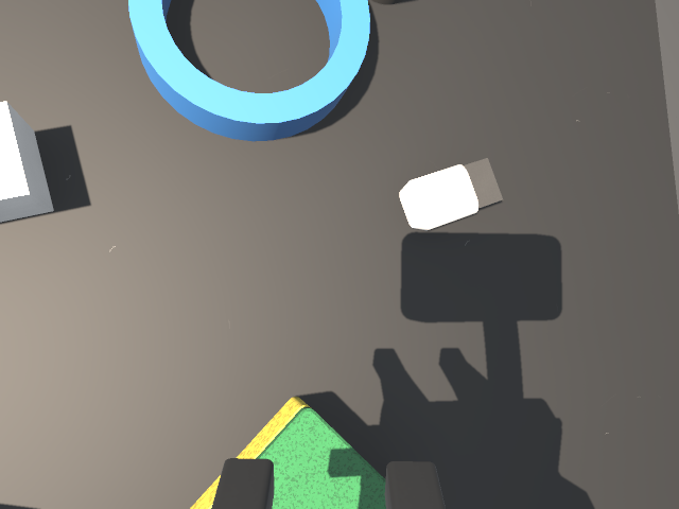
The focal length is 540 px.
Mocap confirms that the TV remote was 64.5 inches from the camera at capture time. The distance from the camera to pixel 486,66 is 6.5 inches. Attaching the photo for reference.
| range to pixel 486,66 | 6.5 inches |
